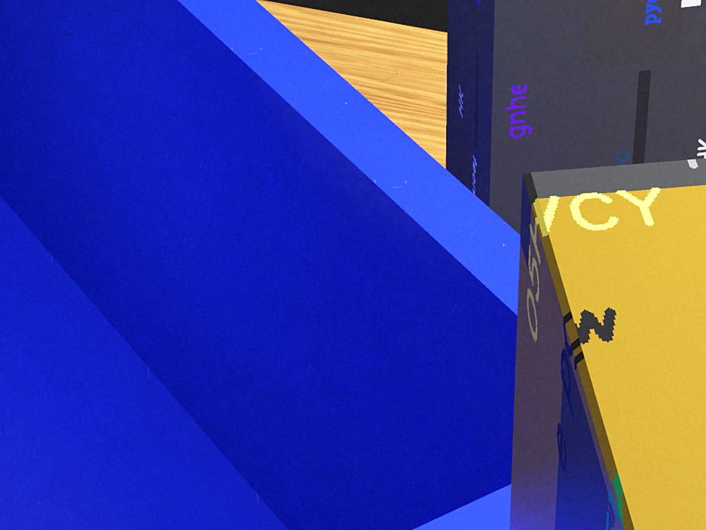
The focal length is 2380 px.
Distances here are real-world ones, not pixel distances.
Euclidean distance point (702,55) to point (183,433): 147 mm
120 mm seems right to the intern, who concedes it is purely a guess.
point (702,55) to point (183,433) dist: 147 mm
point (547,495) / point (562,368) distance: 24 mm
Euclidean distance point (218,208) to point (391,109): 169 mm
